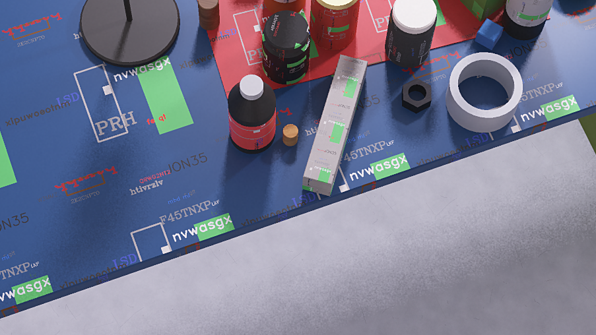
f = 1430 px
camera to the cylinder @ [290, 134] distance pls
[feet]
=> 6.3 ft
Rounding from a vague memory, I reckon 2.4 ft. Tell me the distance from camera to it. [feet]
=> 6.3 ft
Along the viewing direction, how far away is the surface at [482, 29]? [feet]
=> 6.5 ft
